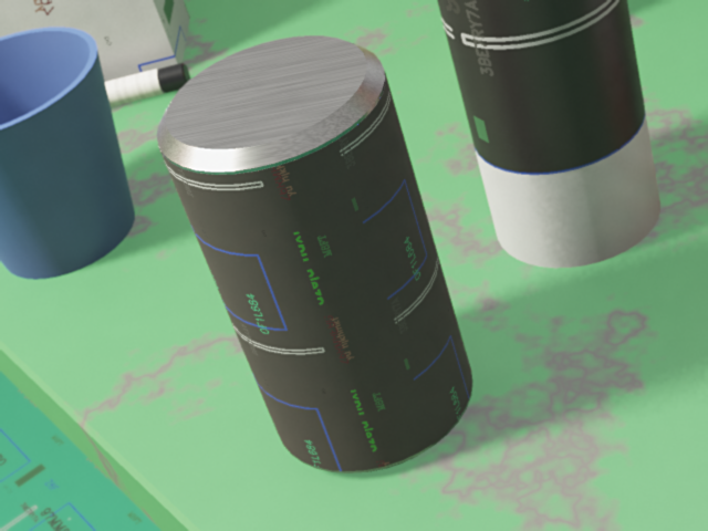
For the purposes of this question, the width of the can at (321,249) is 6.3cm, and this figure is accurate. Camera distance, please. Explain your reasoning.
Actual size ≈ 6.3 cm (as stated)
Edges: (221, 298), (425, 213)
Size in the image = √((425 - 221)² + (298 - 213)²) = 221 px
Focal length ≈ 1380 px
Distance = focal length × actual size / size in the image = 1380 × 6.3 / 221 = 39.3 cm
